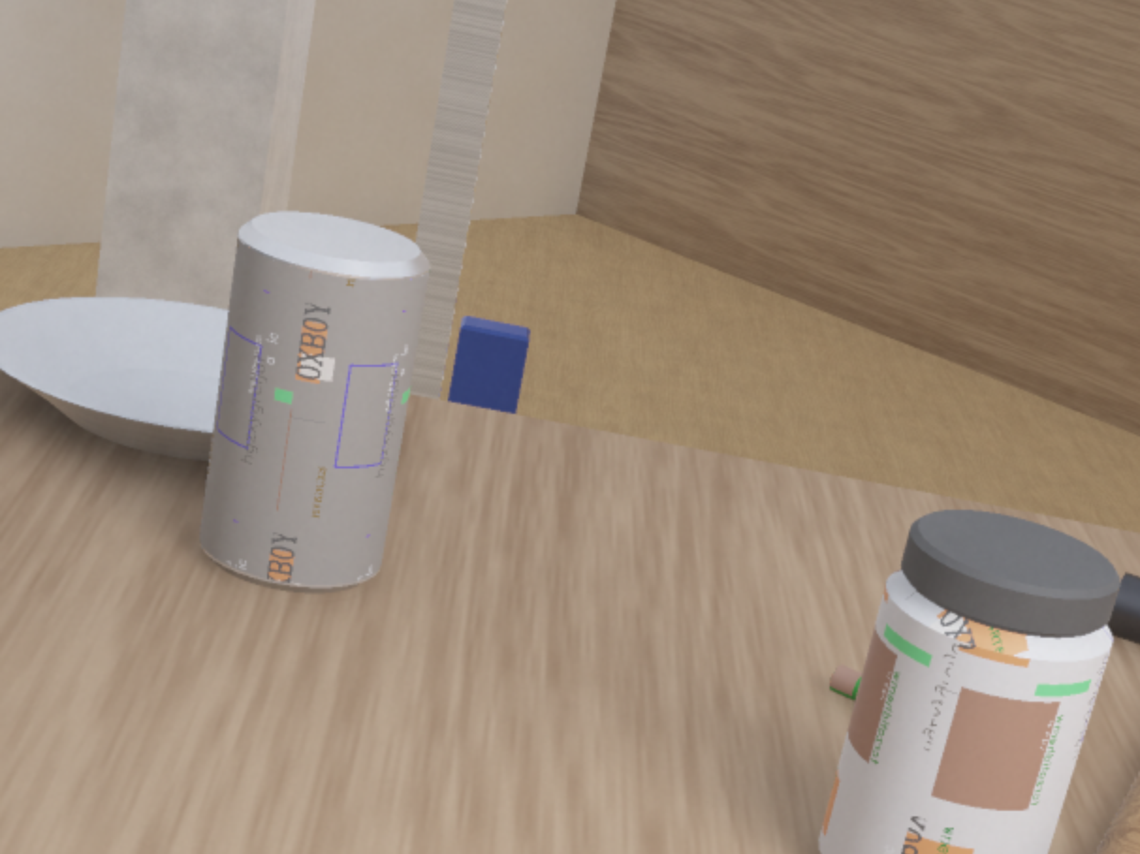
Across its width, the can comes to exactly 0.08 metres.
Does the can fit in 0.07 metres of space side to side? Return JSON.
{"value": false}
